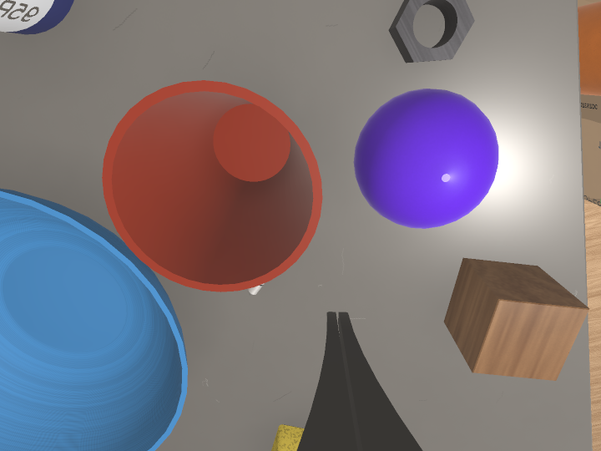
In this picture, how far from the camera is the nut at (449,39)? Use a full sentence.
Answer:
The camera sees the nut at (449,39) at a depth of 7.2 inches.
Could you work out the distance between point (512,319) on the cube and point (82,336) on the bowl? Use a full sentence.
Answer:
The 3D distance between point (512,319) on the cube and point (82,336) on the bowl comes to 10.7 inches.
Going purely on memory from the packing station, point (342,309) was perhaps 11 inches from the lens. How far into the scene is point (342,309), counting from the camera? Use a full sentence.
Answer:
Along the camera's viewing axis, point (342,309) is 10.2 inches out.
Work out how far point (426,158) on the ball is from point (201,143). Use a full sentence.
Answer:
The Euclidean distance from point (426,158) on the ball to point (201,143) measures 4.4 inches.
